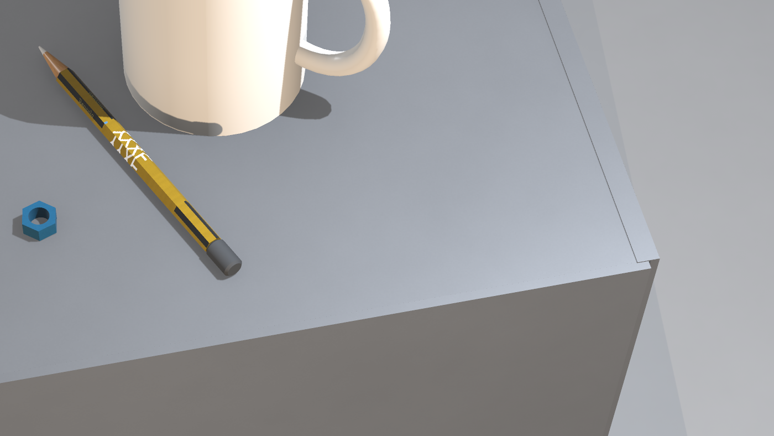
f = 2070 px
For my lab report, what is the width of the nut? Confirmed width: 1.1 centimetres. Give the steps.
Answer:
True size ≈ 1.1 cm (from the question)
There's nothing to calculate: the width is 1.1 cm.
